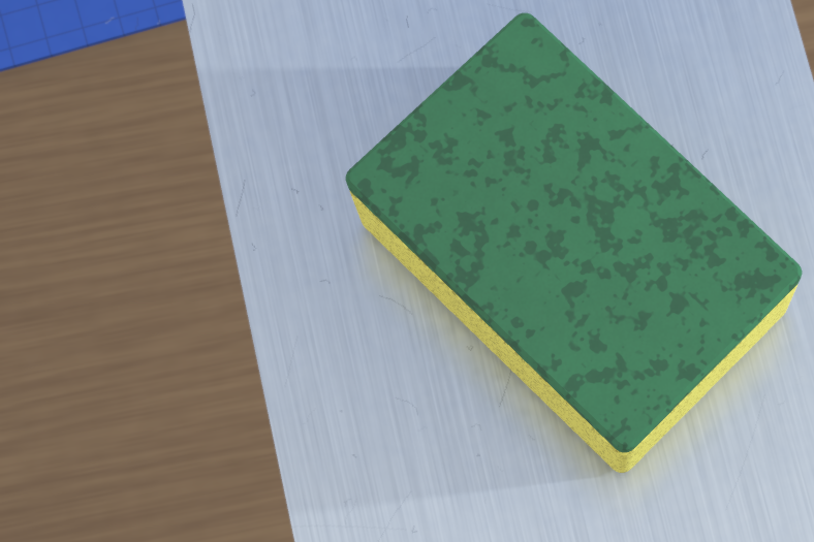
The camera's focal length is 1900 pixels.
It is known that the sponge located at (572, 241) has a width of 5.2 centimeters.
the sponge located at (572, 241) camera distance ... 35.3 centimeters
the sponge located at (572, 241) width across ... 5.2 centimeters
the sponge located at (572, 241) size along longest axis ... 7.6 centimeters
